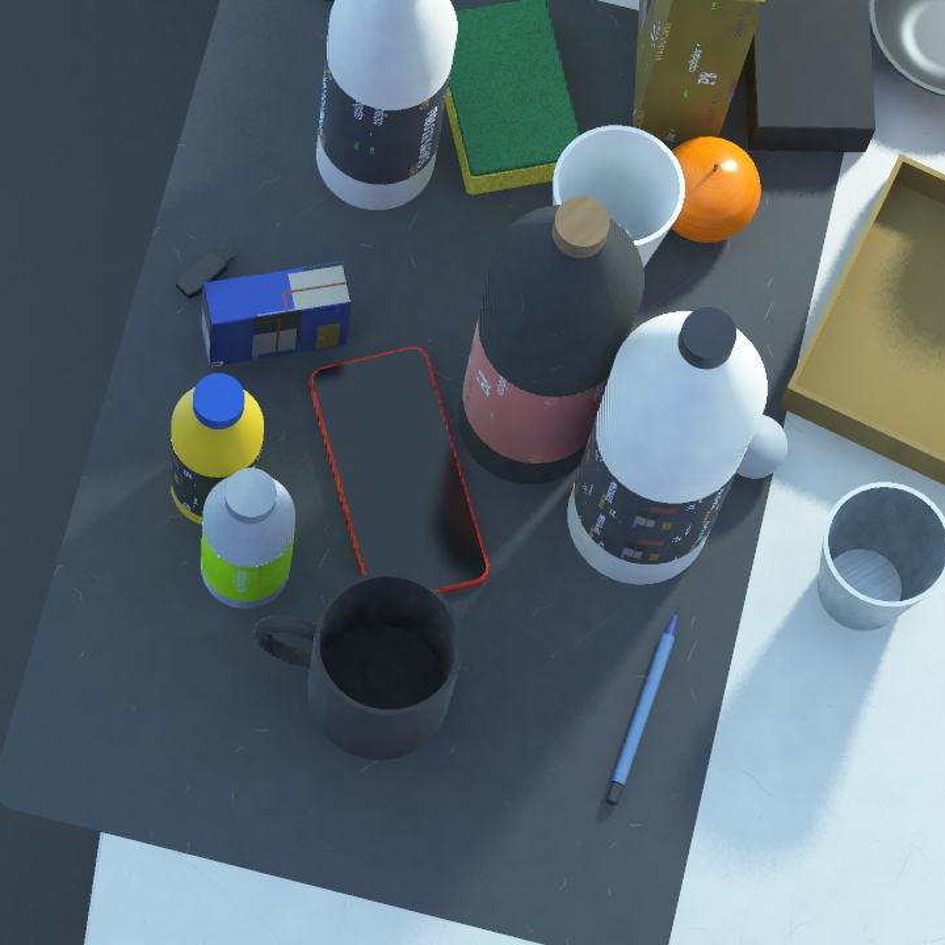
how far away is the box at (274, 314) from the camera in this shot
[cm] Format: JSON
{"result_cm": 222}
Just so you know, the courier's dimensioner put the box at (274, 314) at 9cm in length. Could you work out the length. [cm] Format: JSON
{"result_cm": 9}
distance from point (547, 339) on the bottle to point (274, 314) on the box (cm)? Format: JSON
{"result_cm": 23}
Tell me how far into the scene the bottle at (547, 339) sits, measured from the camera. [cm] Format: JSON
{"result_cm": 201}
